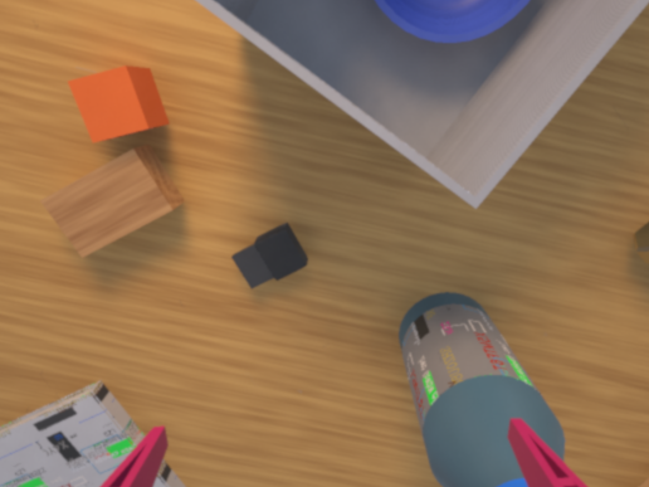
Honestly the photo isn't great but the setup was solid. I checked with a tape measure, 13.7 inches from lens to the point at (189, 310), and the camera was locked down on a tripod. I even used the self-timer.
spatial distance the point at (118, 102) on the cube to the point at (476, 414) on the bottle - 10.2 inches.
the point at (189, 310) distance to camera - 13.7 inches.
